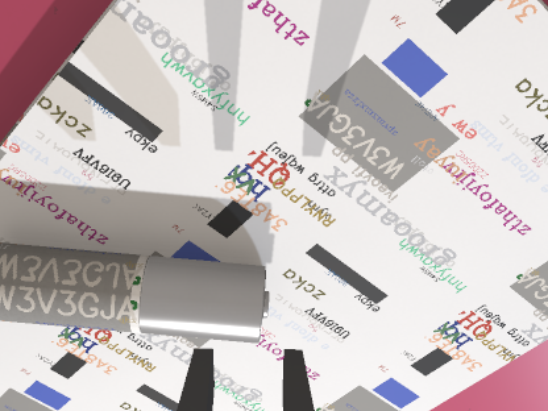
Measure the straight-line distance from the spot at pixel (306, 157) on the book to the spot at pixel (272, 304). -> 0.046m.
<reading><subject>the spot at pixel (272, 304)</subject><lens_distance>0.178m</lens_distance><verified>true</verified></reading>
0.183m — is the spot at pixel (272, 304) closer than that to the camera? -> Yes.
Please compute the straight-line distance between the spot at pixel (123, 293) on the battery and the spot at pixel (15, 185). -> 0.034m.
